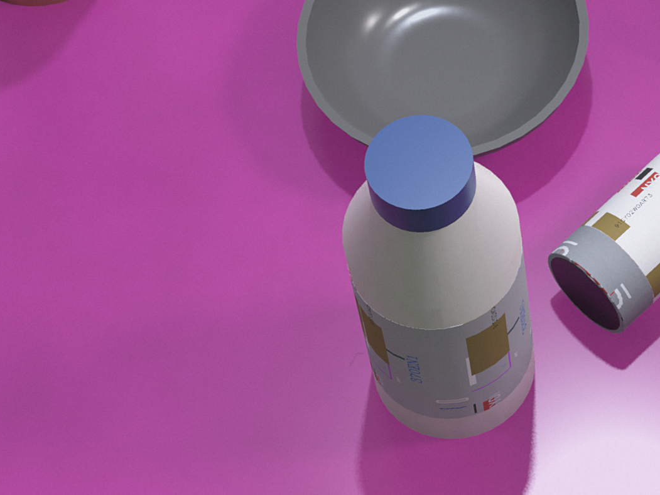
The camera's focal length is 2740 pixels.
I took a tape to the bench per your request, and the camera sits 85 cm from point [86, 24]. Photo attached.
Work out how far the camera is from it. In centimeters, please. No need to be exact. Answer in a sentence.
Point [86, 24] sits 85 cm from the camera.
